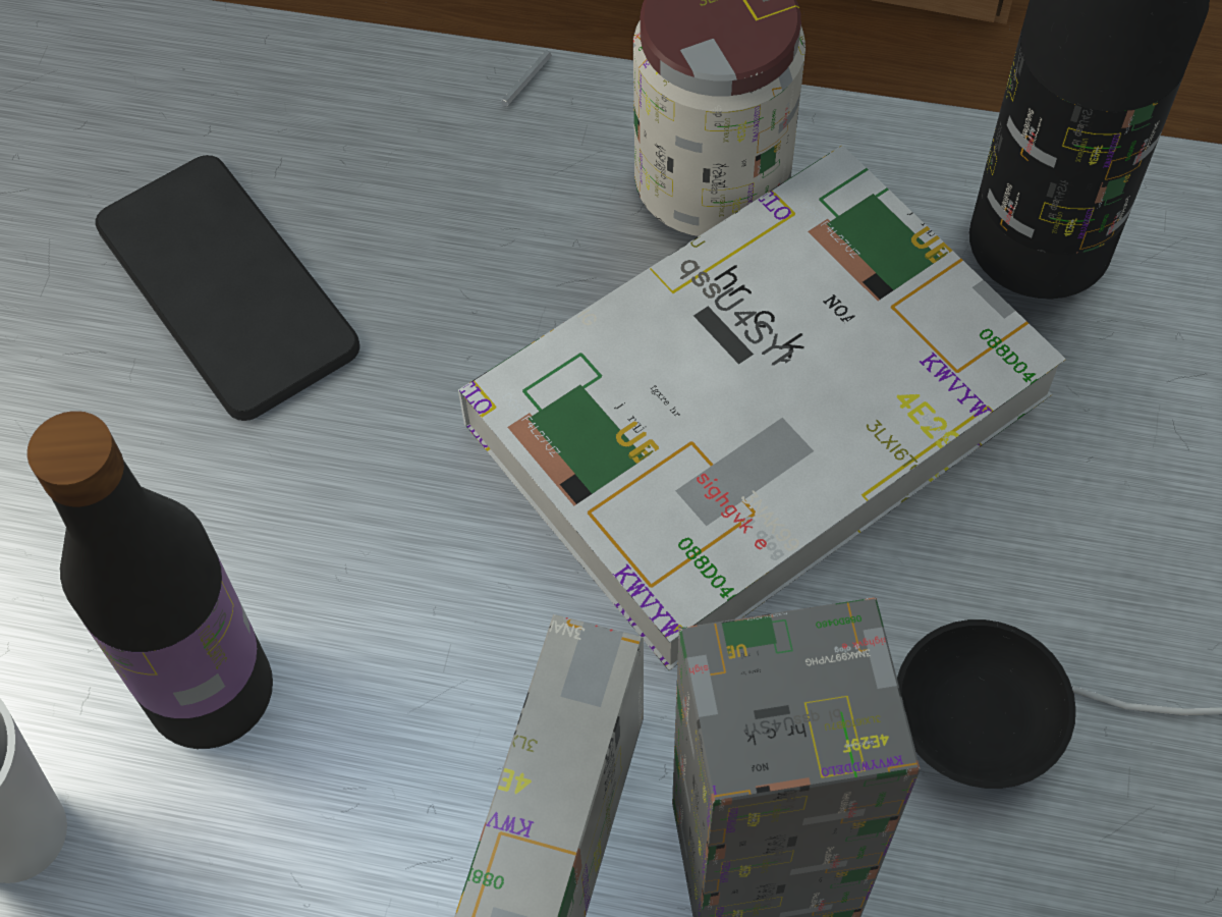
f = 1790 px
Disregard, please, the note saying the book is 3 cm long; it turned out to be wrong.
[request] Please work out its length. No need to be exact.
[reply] 25 cm
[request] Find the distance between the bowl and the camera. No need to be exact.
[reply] 82 cm
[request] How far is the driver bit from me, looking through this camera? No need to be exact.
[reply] 101 cm
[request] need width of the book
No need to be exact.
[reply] 17 cm
